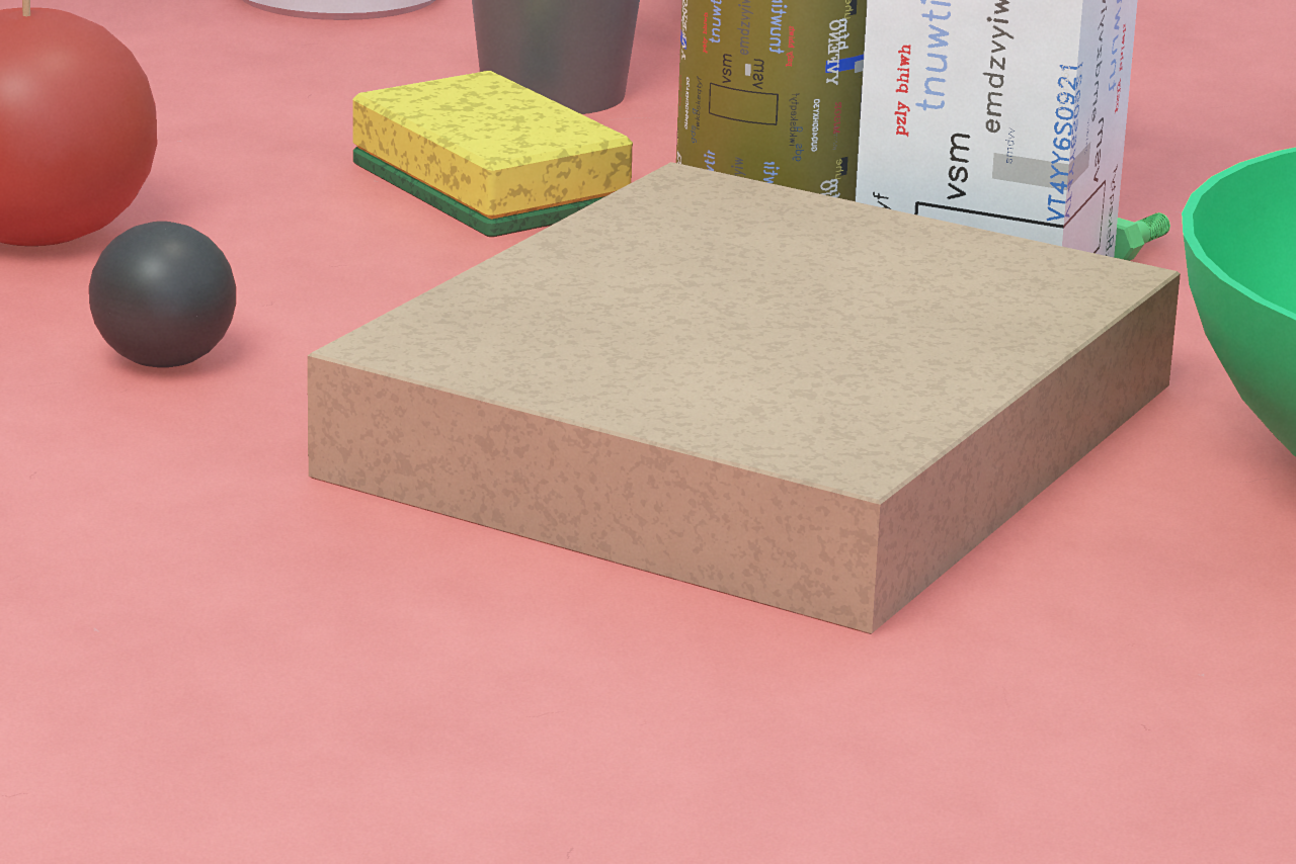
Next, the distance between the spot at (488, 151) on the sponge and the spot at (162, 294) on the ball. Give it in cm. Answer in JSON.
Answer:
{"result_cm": 17.2}
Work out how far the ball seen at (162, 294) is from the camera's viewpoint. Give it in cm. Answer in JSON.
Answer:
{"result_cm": 97}
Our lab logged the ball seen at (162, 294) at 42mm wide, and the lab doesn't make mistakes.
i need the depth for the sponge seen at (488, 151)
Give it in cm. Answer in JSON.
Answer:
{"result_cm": 110.7}
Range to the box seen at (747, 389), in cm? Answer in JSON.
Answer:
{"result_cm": 89.7}
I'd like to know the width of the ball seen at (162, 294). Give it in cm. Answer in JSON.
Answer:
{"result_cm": 4.2}
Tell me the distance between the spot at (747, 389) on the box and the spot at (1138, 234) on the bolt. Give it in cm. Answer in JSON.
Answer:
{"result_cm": 24.9}
